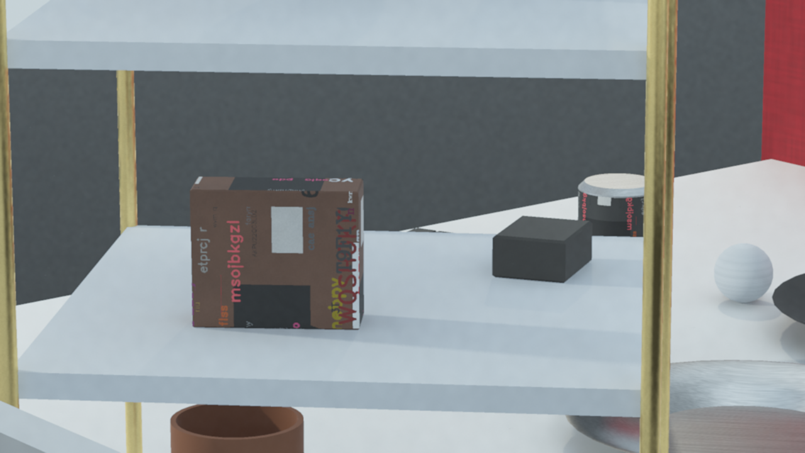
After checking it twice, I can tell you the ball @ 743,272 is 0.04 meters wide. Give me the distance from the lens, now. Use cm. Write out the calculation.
Actual size ≈ 4.0 cm (given)
Endpoints: (722, 252), (764, 293)
Apparent size = √((764 - 722)² + (293 - 252)²) = 59 px
Focal length ≈ 2990 px
Distance = focal length × actual size / apparent size = 2990 × 4.0 / 59 = 202.7 cm
